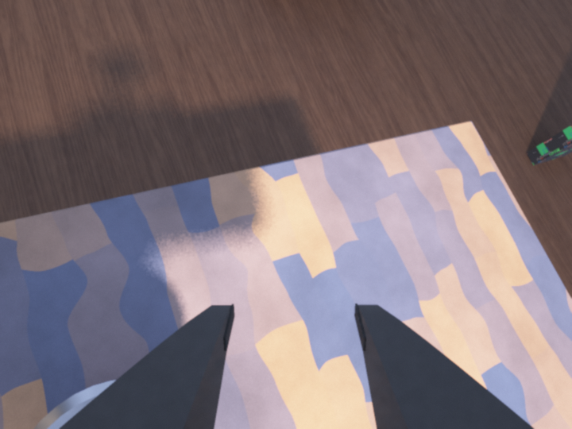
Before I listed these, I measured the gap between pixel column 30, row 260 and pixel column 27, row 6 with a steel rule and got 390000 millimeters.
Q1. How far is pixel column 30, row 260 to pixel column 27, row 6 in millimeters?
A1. I think there's been a mix-up: it looks like 1332 millimeters, not 390000 millimeters.

